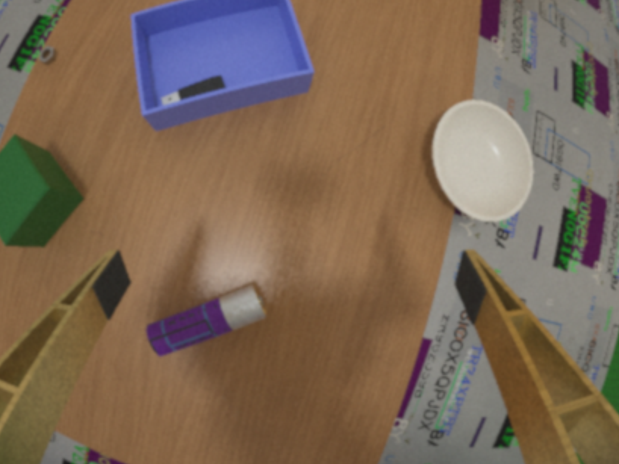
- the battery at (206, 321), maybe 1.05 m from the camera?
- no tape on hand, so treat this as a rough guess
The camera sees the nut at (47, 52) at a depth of 0.2 m.
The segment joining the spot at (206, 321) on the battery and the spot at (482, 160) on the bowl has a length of 0.21 m.
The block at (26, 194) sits 0.16 m from the camera.
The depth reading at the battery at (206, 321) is 0.19 m.
